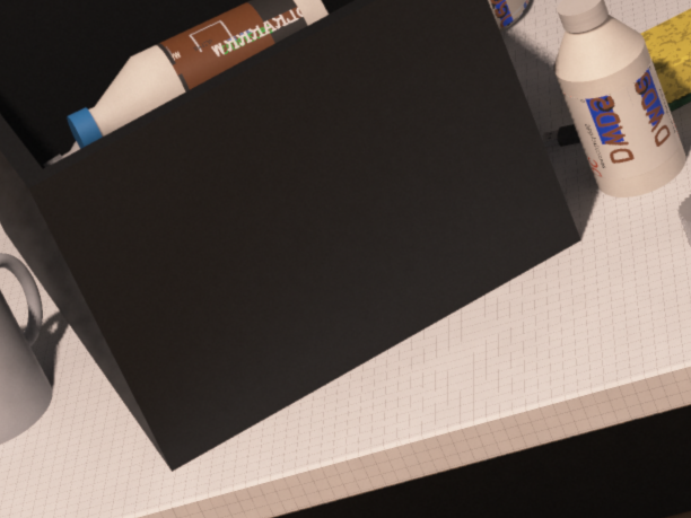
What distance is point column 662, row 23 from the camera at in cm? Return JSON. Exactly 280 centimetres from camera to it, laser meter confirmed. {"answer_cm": 280}
